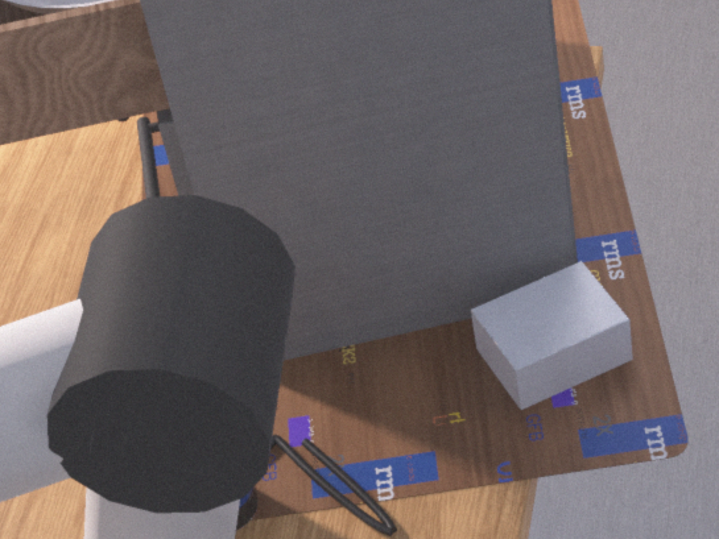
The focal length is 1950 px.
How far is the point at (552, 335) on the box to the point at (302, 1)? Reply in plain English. My estimate is 1 foot.
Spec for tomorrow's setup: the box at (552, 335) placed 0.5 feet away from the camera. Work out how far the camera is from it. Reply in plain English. Somewhere near 4.5 feet.
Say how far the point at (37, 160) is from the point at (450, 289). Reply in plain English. ~1.4 feet
